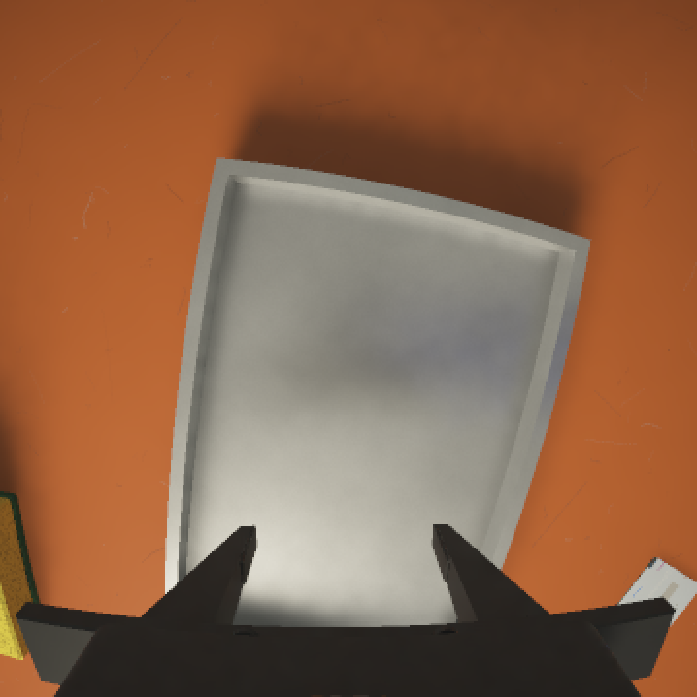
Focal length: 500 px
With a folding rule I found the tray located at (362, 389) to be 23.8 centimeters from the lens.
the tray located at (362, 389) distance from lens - 23.8 centimeters
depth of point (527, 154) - 22.8 centimeters
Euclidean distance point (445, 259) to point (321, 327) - 6.6 centimeters
